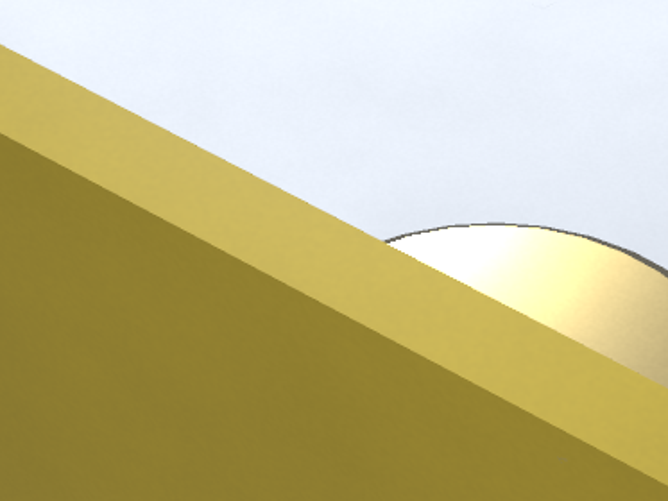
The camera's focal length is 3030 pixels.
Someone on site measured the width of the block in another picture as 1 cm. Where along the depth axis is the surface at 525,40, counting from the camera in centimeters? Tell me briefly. Its depth is about 54.1 centimeters.
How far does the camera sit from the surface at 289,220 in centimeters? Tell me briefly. About 29 centimeters.
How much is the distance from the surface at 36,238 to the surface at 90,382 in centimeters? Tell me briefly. roughly 2.1 centimeters
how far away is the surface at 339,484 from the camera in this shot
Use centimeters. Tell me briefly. Close to 30.4 centimeters.
